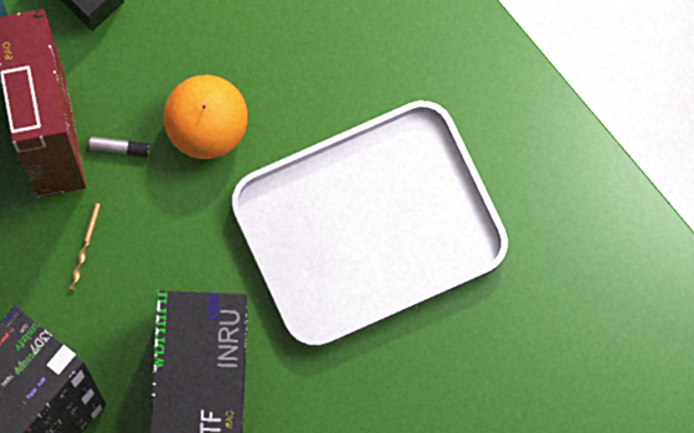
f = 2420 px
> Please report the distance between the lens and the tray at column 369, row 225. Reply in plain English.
The distance between the lens and the tray at column 369, row 225 is 5.8 feet.
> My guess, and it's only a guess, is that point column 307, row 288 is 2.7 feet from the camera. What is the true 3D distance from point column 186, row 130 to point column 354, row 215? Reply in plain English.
Between point column 186, row 130 and point column 354, row 215, the distance is 0.5 feet.
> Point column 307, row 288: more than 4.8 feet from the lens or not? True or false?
True.
